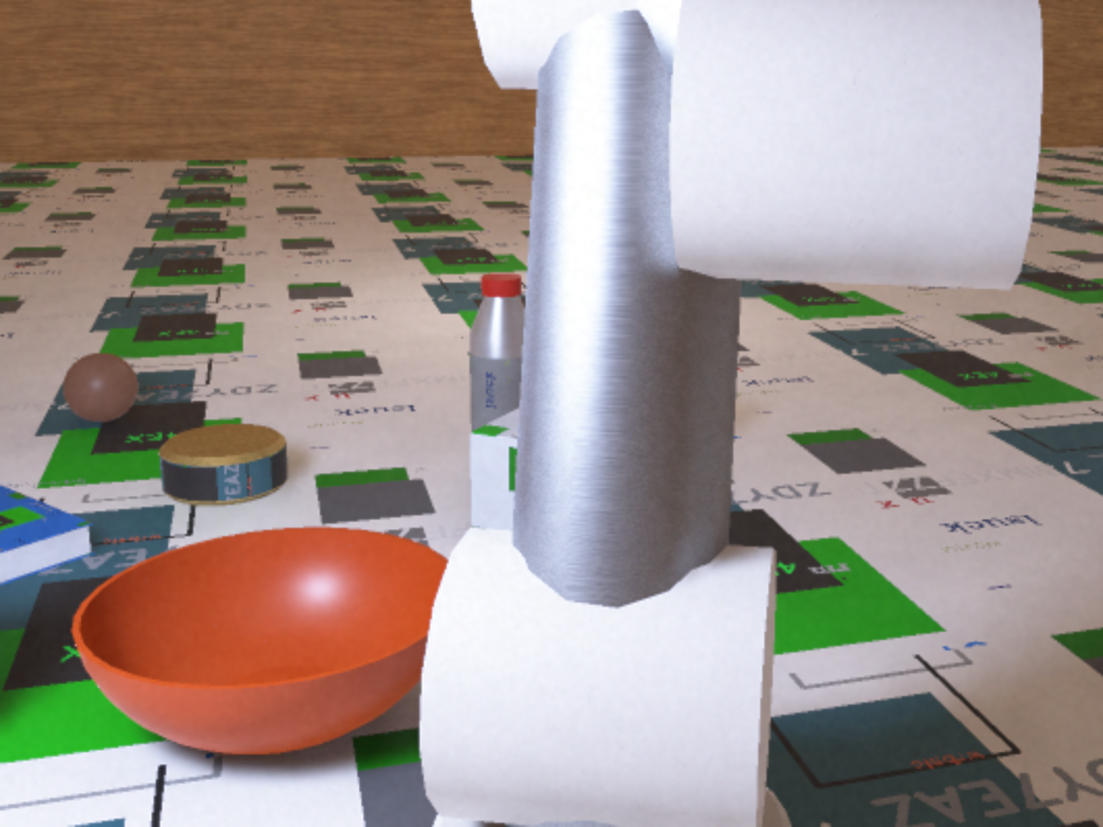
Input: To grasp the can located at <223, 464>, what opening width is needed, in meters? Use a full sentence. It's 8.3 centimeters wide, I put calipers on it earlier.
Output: The width of the can located at <223, 464> is 0.083 m.
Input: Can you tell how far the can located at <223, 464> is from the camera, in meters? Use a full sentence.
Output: In camera coordinates, the can located at <223, 464> has a depth of 0.865 m.
